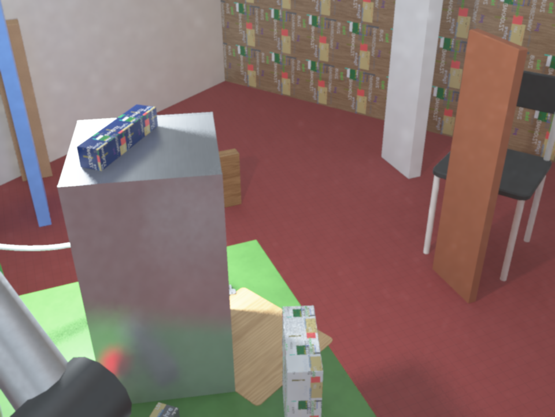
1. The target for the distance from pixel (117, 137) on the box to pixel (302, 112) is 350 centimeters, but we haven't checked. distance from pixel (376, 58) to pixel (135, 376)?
348.1 centimeters
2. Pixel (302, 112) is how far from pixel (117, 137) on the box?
361.7 centimeters
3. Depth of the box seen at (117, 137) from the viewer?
104 centimeters
